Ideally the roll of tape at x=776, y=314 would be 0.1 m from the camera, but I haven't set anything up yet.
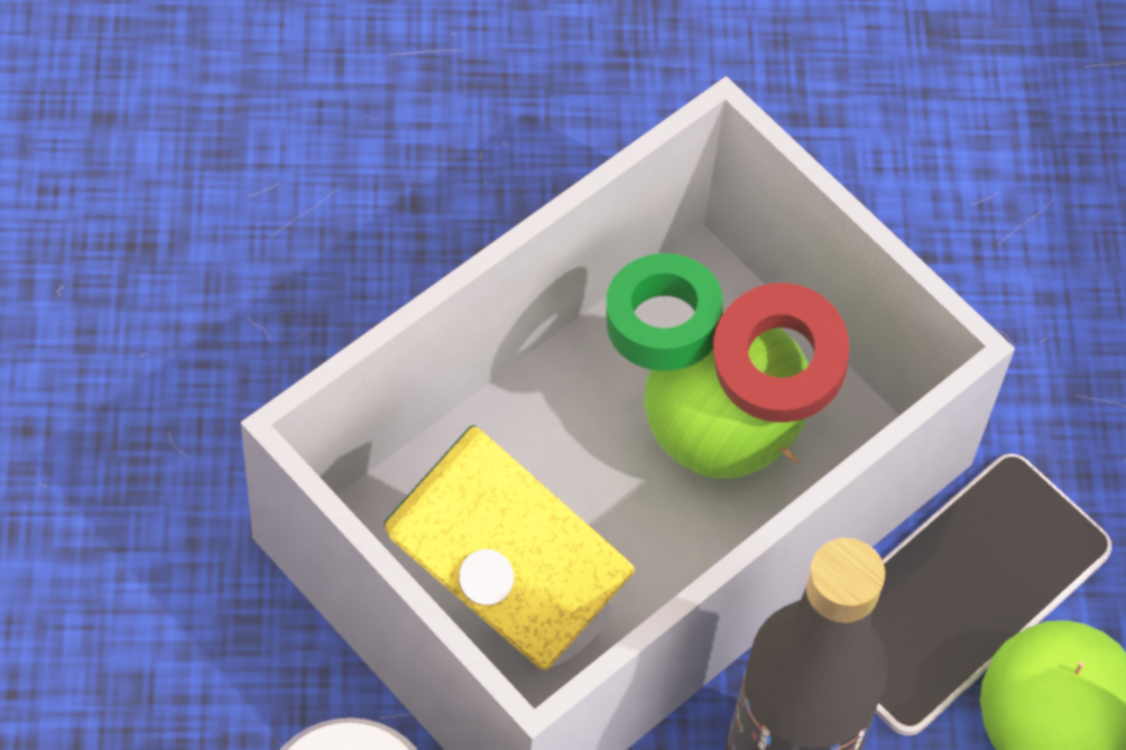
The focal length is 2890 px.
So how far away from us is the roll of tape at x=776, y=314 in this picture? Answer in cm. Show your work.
Actual size ~ 6.3 cm
Opposite edges: (714, 352), (848, 352)
Apparent size = 848 - 714 = 134 px
Distance = focal length * actual size / apparent size = 2890 * 6.3 / 134 = 135.9 cm
